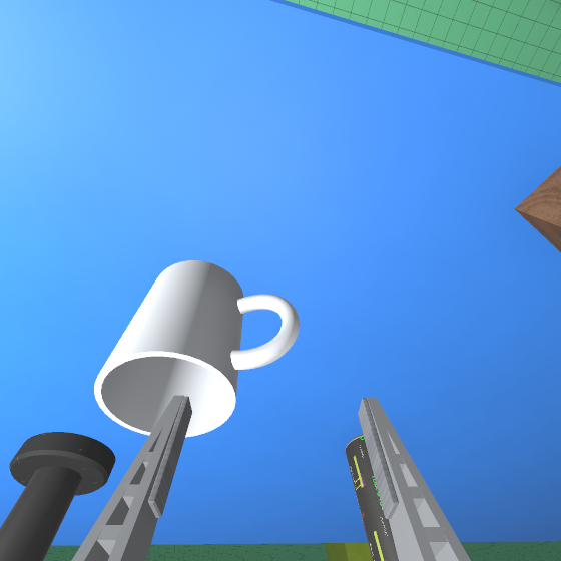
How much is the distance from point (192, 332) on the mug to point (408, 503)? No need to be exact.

~4 inches

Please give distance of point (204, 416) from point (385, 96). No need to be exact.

~8 inches

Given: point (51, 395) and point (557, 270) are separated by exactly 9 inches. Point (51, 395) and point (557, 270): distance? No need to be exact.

9 inches

